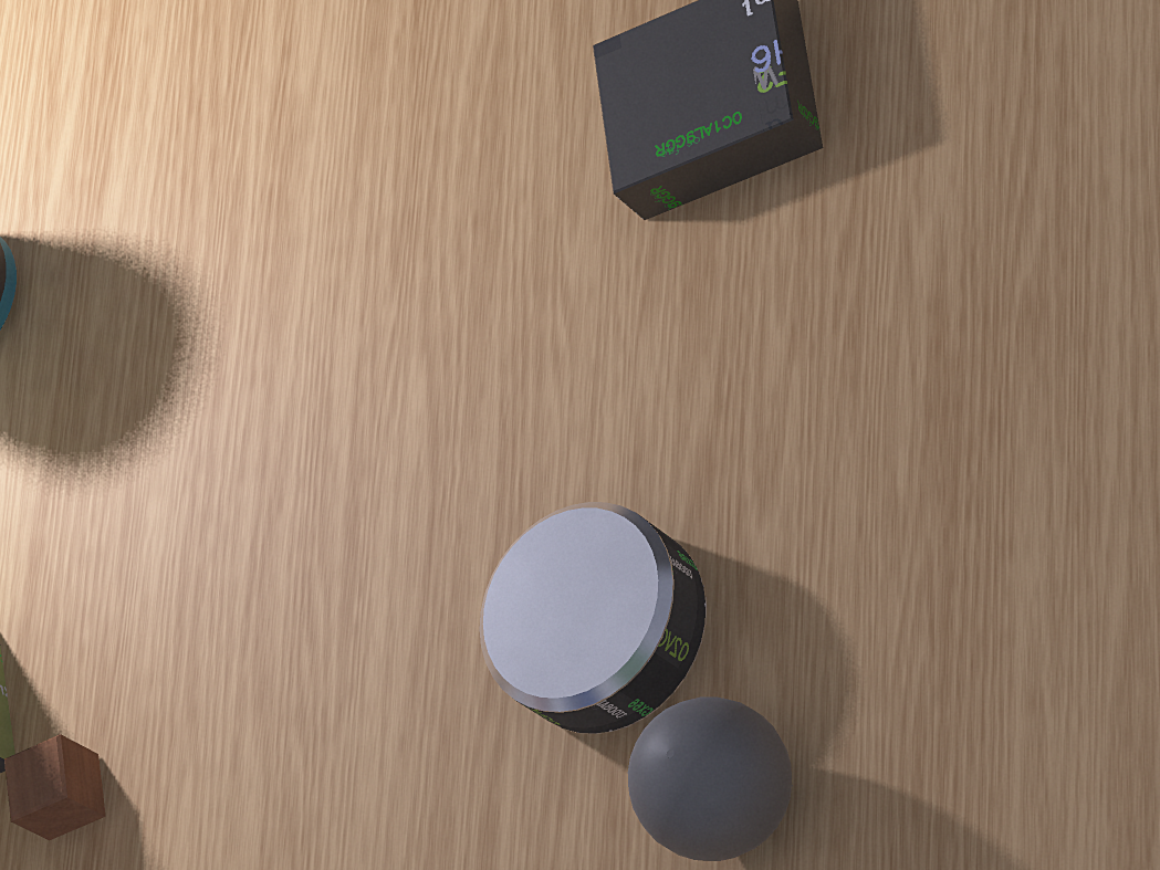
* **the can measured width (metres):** 0.09
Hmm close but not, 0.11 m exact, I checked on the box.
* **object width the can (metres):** 0.11
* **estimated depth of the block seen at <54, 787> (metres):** 2.05
